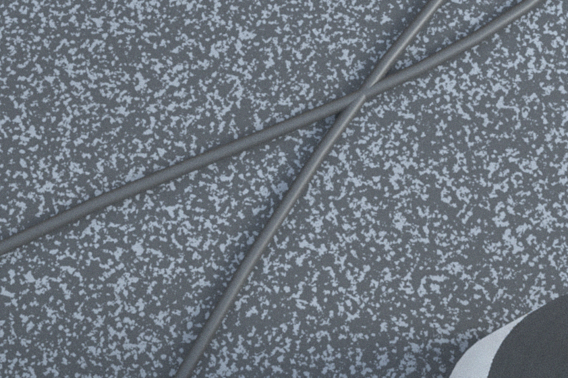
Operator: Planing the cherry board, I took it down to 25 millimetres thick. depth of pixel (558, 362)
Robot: 193 millimetres
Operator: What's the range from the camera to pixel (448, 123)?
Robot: 319 millimetres
